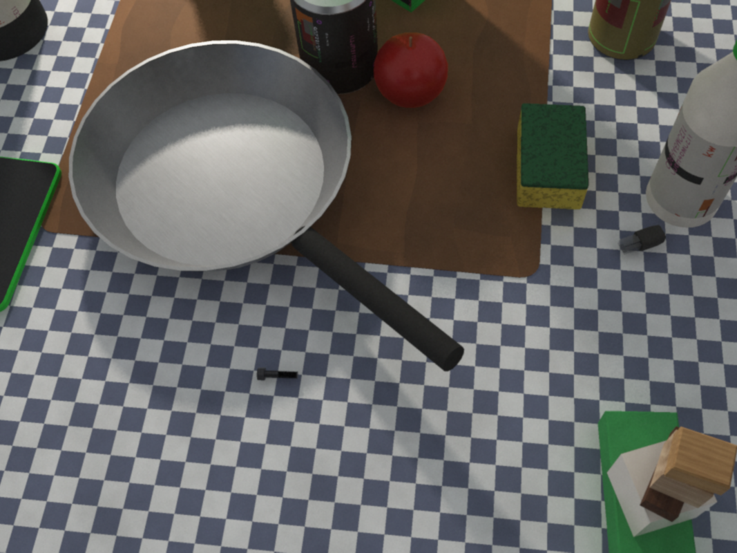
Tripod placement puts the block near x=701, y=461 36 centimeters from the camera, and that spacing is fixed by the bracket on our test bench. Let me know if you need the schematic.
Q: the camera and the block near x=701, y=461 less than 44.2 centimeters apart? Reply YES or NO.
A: YES
